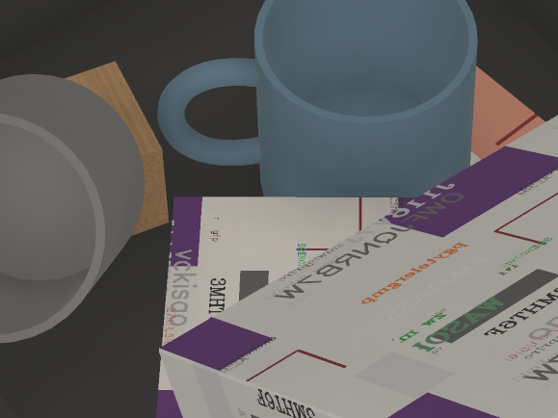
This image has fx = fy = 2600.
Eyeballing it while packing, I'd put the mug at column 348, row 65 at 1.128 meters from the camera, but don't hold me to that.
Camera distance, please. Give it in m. 0.999
